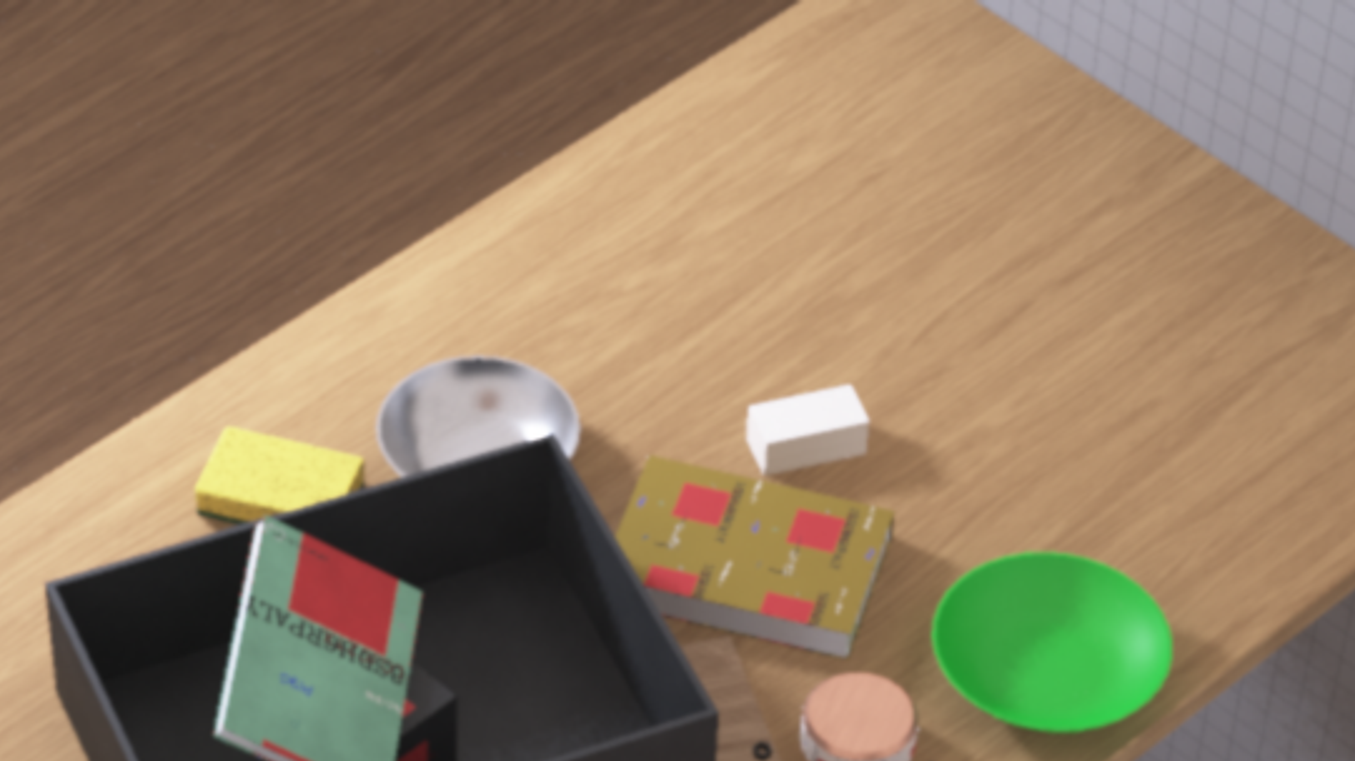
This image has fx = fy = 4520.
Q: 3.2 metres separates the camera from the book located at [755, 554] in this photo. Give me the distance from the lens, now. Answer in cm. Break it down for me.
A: Depth = 320.0 cm (from the question)
There's nothing to calculate: the depth is 320.0 cm.
